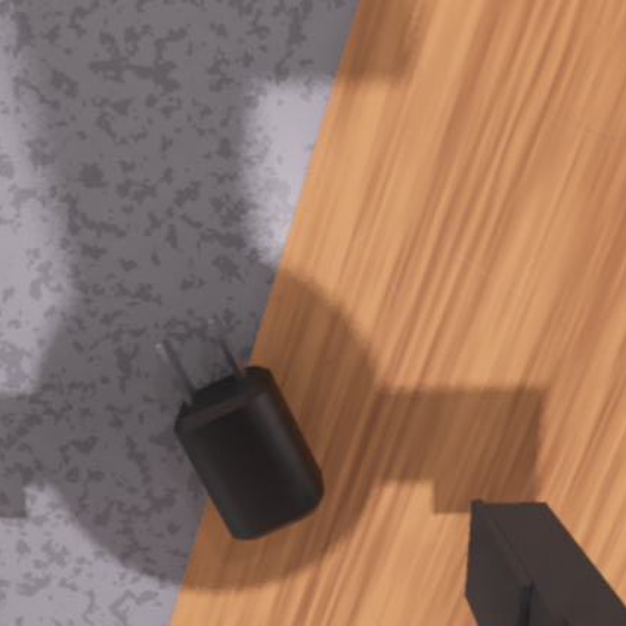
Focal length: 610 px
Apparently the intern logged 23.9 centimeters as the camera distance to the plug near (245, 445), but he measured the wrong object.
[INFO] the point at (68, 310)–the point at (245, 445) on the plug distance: 5.5 centimeters
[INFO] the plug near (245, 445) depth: 13.2 centimeters
